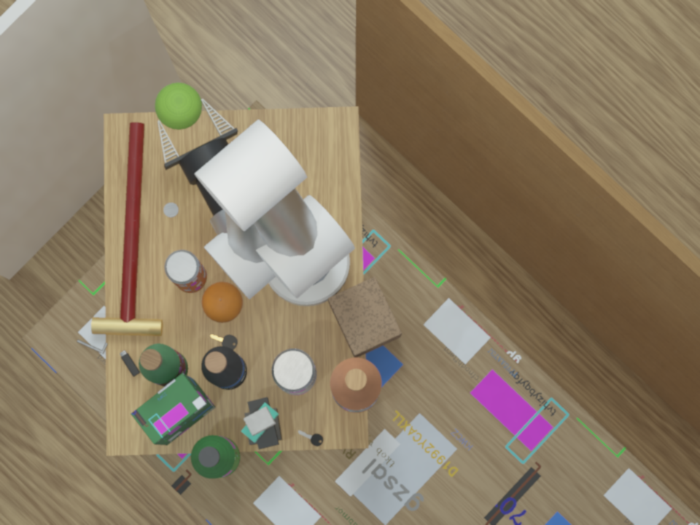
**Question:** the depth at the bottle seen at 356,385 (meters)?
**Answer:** 2.14

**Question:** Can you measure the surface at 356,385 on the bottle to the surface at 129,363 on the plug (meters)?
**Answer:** 0.46

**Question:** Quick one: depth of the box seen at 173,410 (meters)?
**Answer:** 2.27

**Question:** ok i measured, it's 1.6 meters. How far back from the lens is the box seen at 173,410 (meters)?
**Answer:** 1.6

